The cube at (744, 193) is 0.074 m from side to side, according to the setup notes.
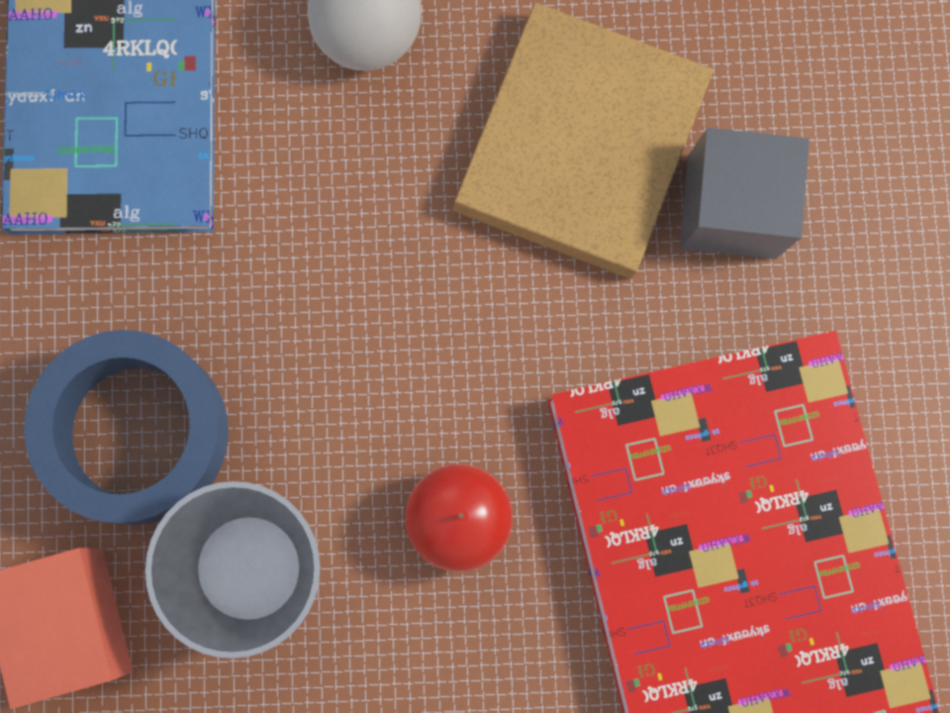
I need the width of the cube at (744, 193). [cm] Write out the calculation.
Real span ~ 7.4 cm (your figure)
There's nothing to calculate: the width is 7.4 cm.
